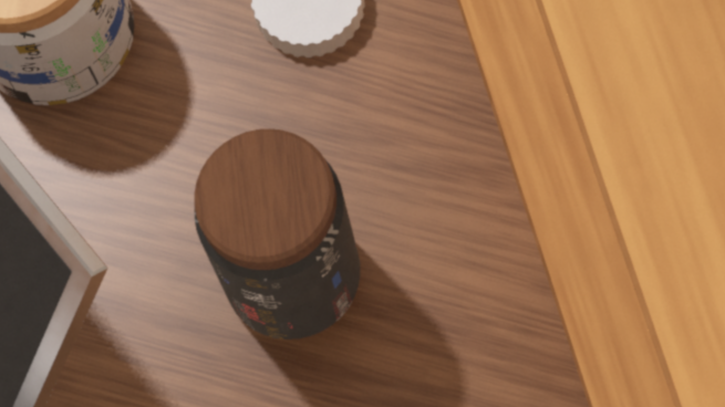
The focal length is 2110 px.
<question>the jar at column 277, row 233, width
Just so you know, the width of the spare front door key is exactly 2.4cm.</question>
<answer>6cm</answer>
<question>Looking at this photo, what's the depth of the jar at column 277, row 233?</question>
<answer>88cm</answer>
